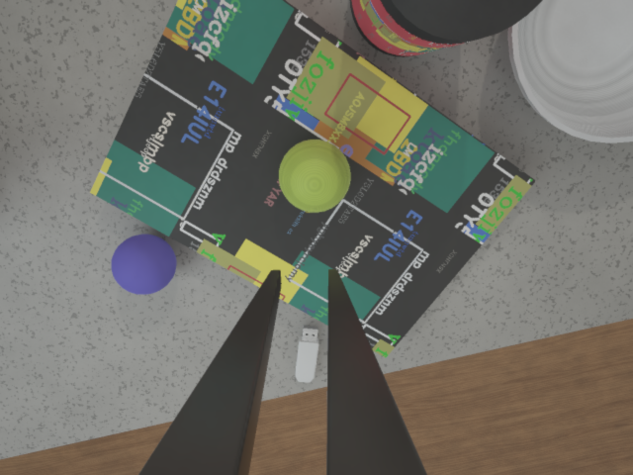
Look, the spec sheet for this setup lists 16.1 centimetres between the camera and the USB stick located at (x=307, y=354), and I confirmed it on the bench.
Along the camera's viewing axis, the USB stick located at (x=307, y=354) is 16.1 centimetres out.
